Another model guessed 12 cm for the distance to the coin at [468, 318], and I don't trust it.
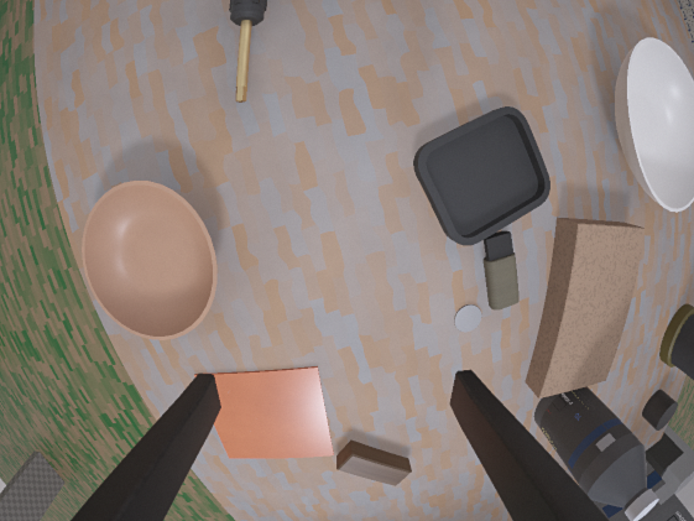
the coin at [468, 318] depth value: 24.9 cm
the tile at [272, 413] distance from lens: 26.4 cm
